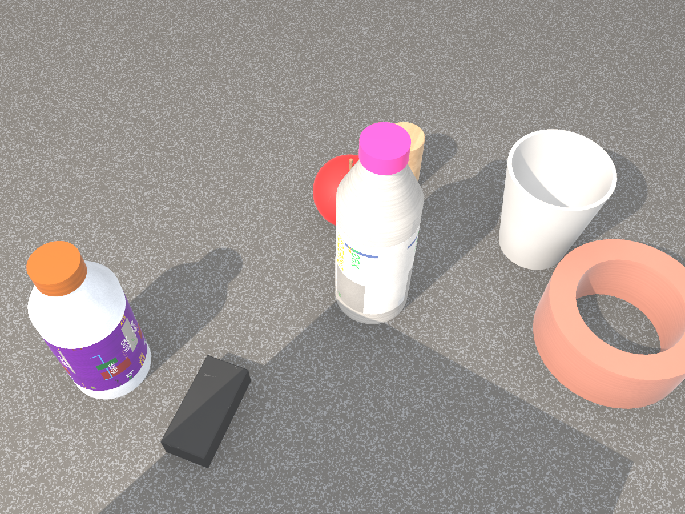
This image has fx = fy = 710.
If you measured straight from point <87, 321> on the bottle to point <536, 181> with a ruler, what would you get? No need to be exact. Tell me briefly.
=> About 14 in apart.
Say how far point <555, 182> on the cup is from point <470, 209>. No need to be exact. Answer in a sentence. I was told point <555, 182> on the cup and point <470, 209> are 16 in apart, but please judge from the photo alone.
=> They're about 3 in apart.
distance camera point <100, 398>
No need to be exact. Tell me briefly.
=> Roughly 19 in from the viewpoint.
